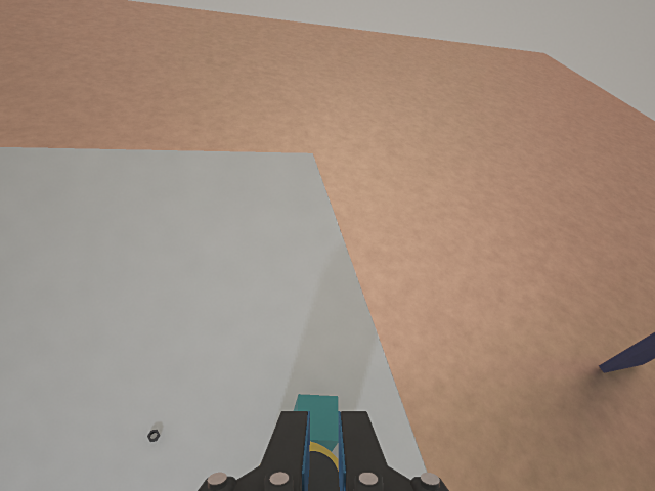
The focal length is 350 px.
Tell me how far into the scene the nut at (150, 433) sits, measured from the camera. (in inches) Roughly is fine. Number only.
14

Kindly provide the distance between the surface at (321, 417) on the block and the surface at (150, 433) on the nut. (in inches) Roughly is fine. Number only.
7

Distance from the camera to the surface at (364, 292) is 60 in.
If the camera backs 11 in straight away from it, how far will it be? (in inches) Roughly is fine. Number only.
71

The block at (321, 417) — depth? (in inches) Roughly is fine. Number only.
13

